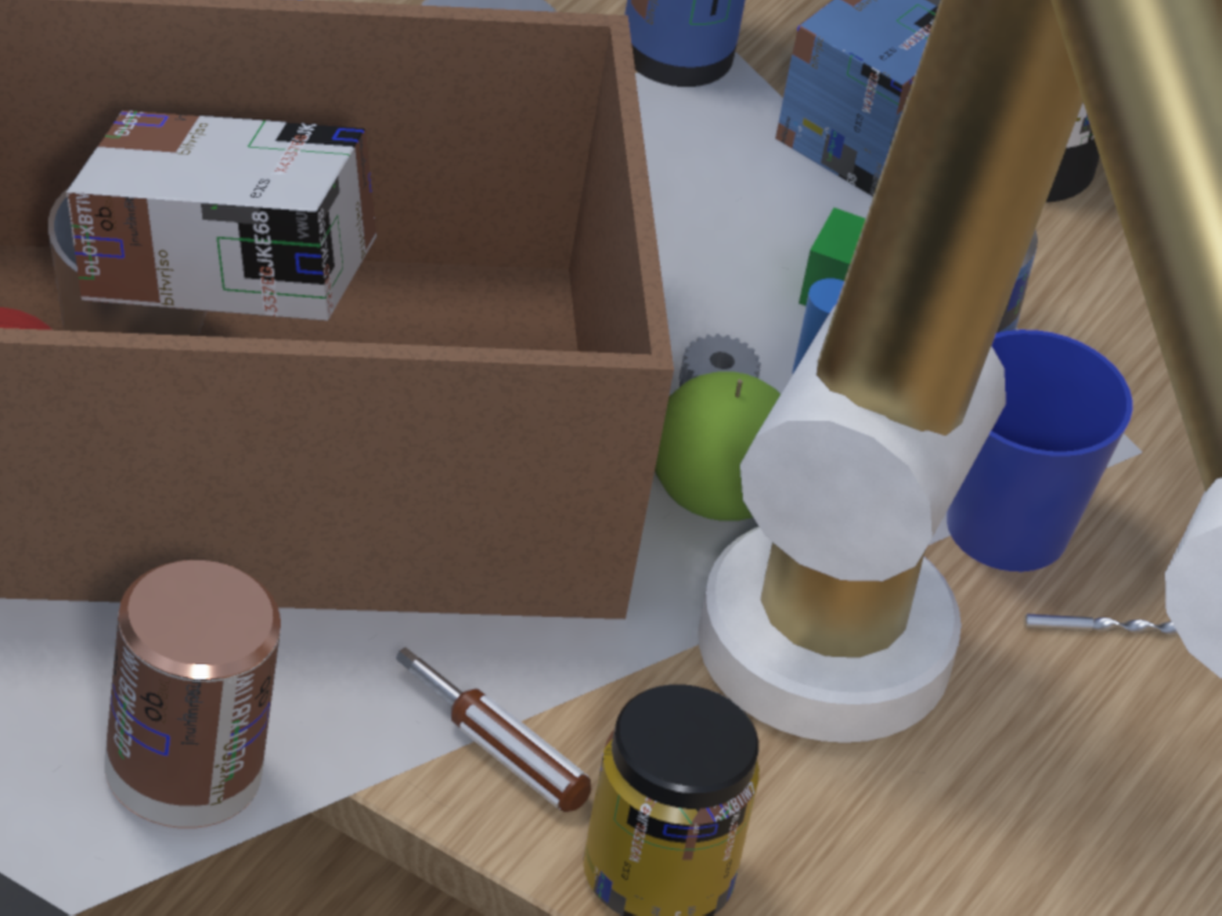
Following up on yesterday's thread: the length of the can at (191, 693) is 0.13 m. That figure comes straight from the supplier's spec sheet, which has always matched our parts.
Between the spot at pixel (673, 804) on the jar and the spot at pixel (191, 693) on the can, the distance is 0.23 m.
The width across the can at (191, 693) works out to 0.07 m.
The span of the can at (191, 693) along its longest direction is 0.13 m.
